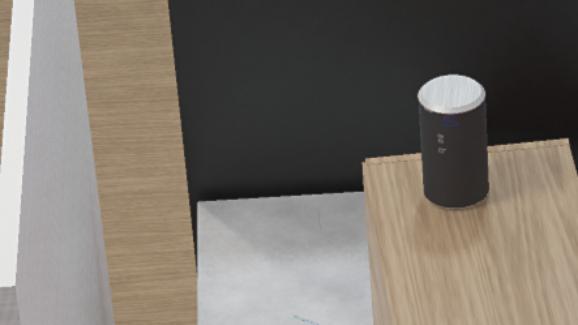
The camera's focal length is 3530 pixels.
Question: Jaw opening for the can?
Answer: 6 centimetres

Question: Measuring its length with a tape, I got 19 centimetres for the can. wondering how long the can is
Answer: 19 centimetres

